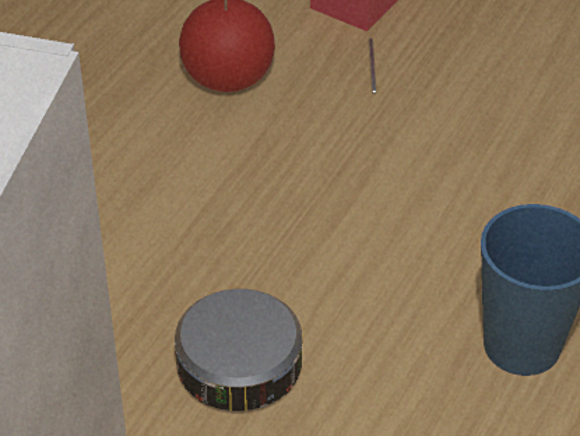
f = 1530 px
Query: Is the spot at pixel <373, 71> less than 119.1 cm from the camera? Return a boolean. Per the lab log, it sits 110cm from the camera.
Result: True
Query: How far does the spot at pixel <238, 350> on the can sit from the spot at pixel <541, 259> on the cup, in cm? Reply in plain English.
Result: I get 18.9 cm.
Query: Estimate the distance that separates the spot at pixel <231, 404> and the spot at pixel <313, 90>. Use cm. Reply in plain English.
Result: Straight line: 29.4 cm.
